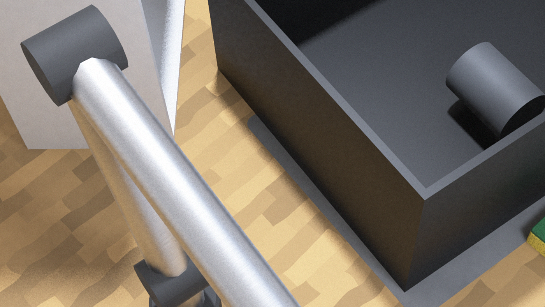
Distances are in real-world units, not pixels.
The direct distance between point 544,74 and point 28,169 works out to 0.683 m.
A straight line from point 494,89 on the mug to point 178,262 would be 0.434 m long.
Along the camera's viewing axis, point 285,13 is 1.2 m out.
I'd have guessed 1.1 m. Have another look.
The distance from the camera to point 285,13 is 1.2 m.
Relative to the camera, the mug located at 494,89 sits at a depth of 1.066 m.
